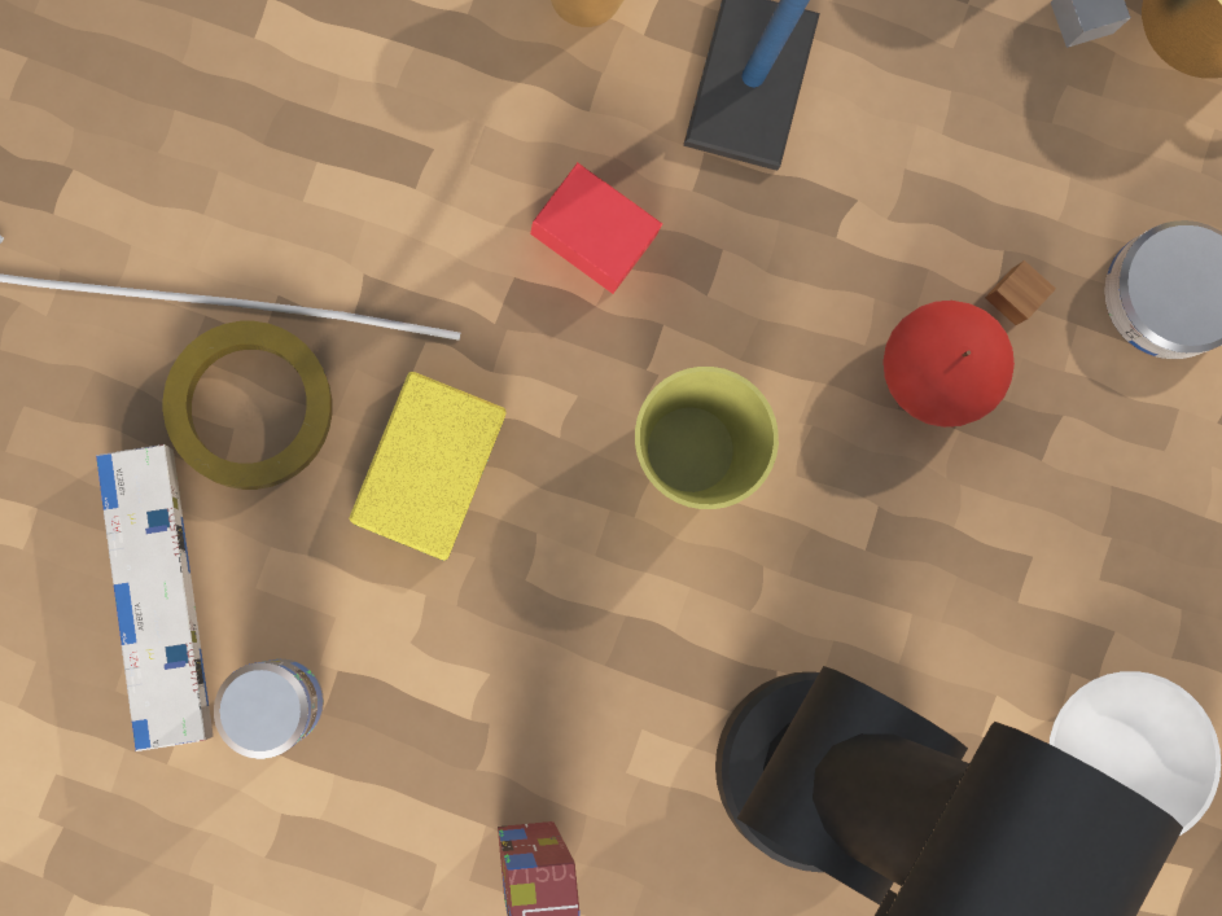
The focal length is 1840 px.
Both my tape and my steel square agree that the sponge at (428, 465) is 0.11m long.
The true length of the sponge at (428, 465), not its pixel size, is 0.11m.
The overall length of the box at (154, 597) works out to 0.197m.
